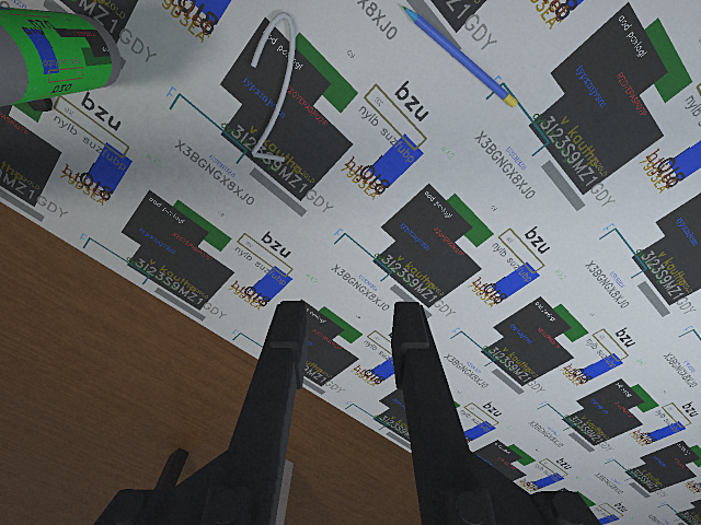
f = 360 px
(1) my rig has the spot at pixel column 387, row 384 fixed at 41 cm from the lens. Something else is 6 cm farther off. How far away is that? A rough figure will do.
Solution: 47 cm
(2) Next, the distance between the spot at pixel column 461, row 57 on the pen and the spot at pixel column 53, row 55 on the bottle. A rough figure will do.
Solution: ~23 cm
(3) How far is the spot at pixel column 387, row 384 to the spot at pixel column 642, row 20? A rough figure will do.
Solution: ~37 cm
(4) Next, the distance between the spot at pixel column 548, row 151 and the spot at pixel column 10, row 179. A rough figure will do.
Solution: ~42 cm
